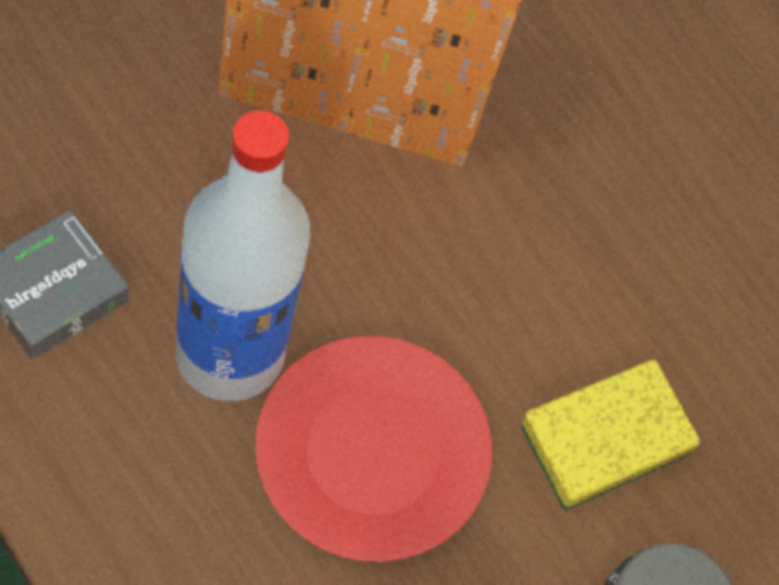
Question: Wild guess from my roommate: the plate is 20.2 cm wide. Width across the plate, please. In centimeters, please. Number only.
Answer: 16

